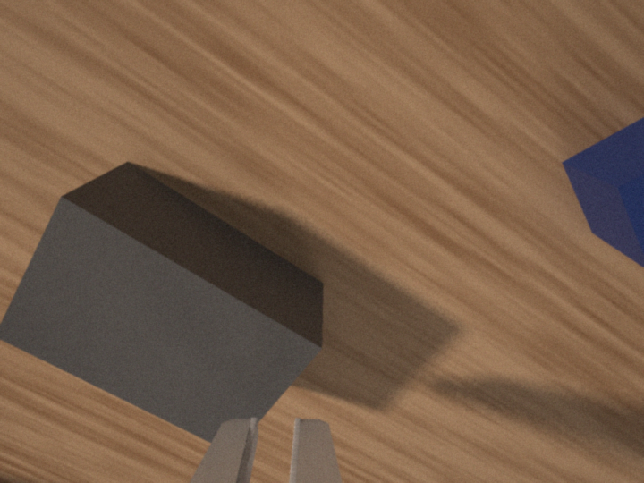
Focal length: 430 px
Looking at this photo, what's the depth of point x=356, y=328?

~5 inches

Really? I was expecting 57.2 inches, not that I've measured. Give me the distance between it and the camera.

~5 inches

